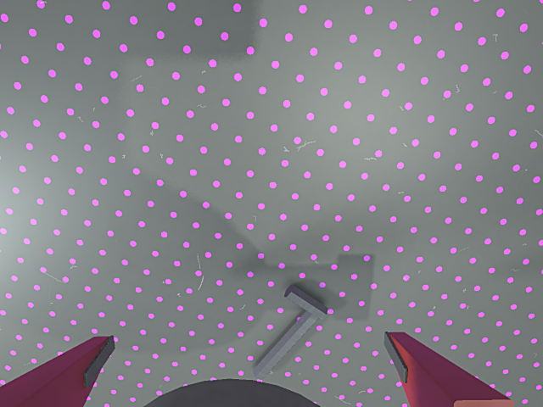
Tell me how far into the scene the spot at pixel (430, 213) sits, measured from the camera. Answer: The depth is 16.2 cm.
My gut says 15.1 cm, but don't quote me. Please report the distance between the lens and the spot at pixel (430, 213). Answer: 16.2 cm or so.
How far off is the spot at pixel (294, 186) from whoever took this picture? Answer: The camera is 15.9 cm from the spot at pixel (294, 186).
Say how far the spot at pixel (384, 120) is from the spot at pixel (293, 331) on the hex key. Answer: Straight line: 10.4 cm.
